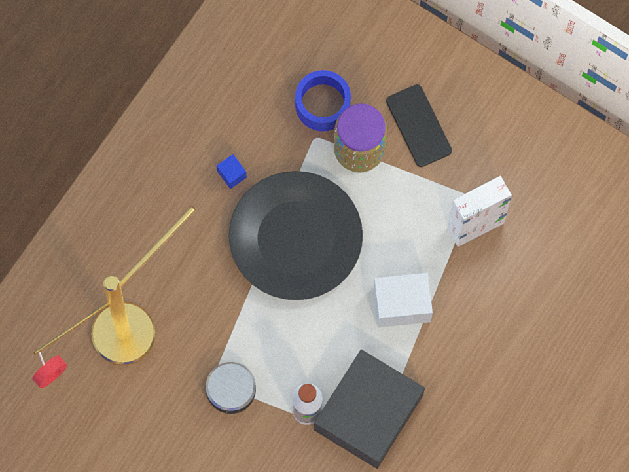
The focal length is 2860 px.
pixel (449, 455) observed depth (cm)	486
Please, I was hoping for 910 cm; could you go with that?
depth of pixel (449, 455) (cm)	486
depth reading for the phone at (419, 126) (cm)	501
